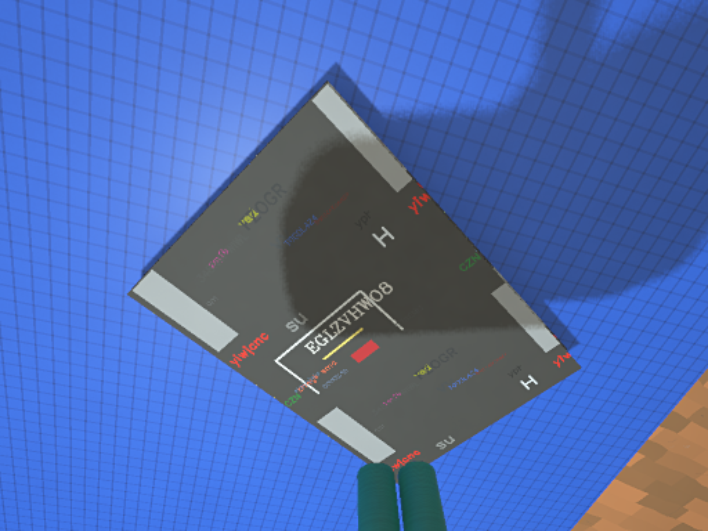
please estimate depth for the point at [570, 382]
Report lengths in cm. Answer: It's roughly 23.5 cm from the lens.
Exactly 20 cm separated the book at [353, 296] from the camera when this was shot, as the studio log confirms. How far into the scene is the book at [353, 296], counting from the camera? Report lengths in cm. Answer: From what you told me, 20 cm.
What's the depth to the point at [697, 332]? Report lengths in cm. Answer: That's 23.8 cm.
